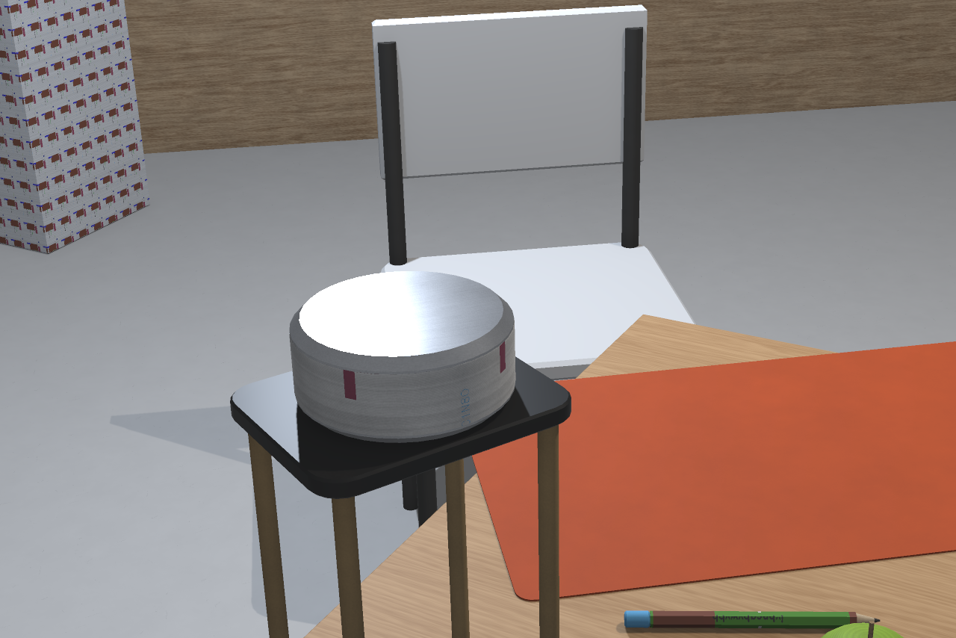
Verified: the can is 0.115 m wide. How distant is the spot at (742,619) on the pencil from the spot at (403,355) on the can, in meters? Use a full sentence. The distance from the spot at (403,355) on the can to the spot at (742,619) on the pencil is 0.567 m.
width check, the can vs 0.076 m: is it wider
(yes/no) Yes.
